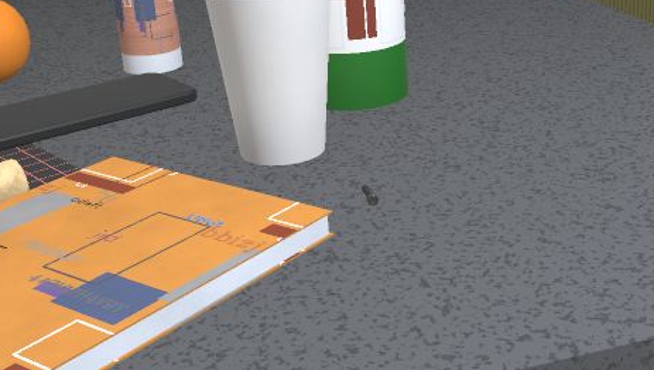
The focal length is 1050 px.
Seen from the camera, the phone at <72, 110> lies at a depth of 28.7in.
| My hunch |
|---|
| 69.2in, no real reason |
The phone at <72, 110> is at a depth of 28.7in.
